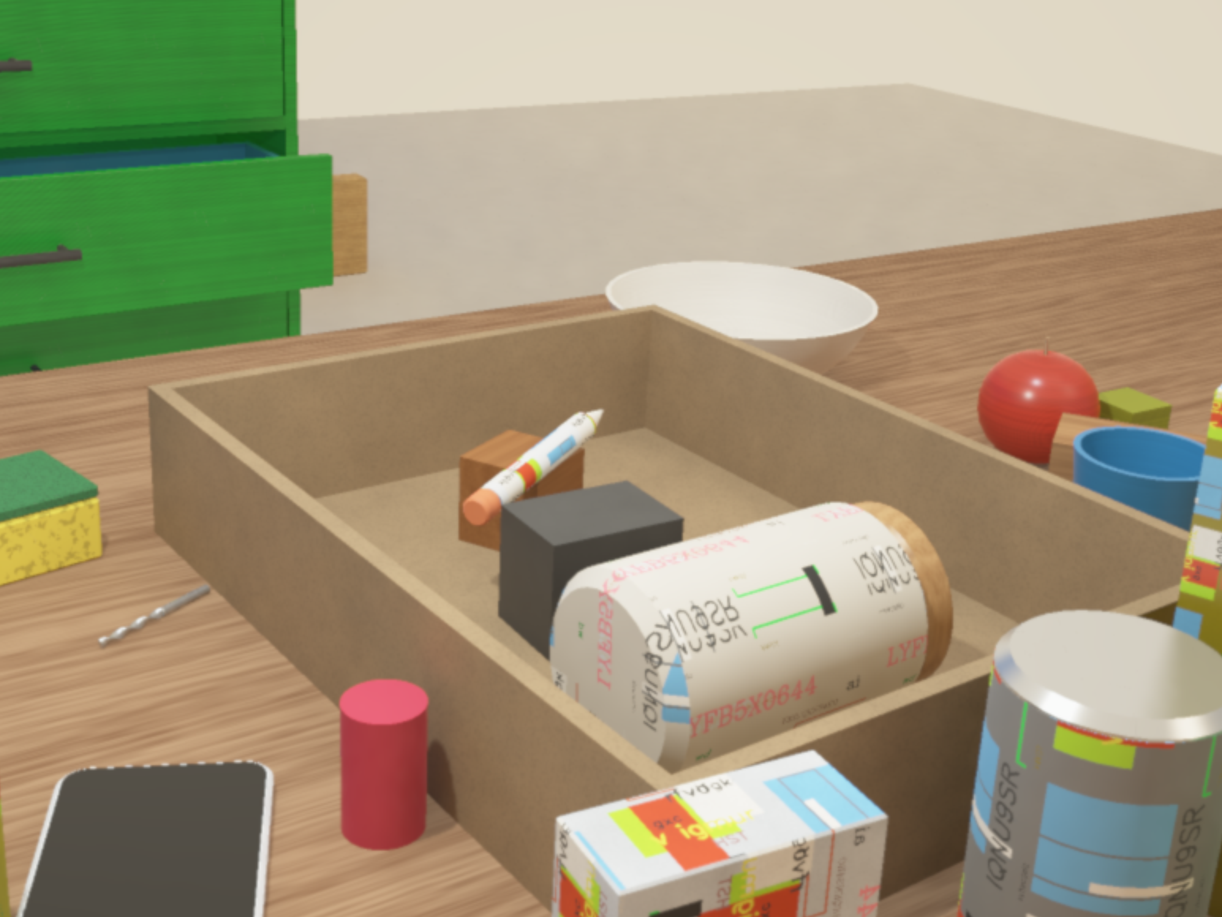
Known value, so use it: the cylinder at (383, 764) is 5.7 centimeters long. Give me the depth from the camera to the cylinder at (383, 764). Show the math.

Actual size = 5.7 cm, as given
Opposite edges: (384, 680), (384, 849)
Size in the image = 849 - 680 = 169 px
Focal length ≈ 1630 px
Distance from the camera = focal length × actual size / size in the image = 1630 × 5.7 / 169 = 55.0 cm
